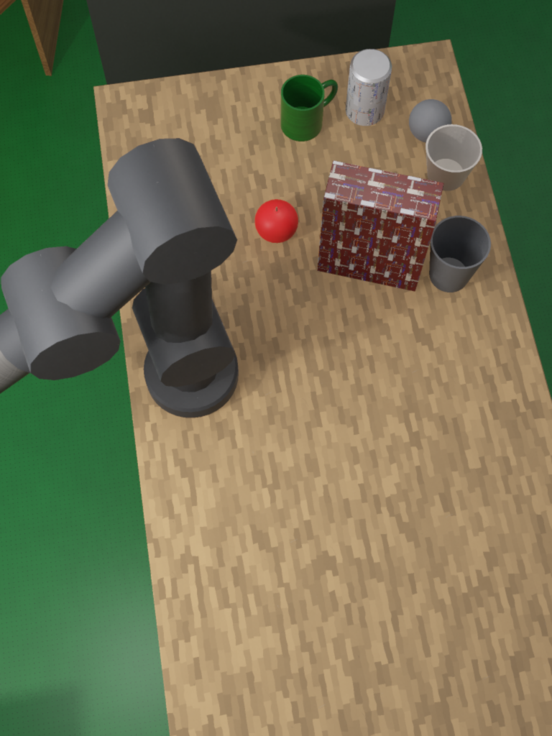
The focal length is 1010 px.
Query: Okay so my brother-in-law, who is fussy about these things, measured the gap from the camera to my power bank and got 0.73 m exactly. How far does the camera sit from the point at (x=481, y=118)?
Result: 2.515 m
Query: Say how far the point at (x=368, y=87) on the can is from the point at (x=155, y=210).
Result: 0.68 m
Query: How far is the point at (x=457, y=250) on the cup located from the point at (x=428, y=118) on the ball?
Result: 0.226 m
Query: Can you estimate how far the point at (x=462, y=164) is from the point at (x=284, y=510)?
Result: 0.647 m
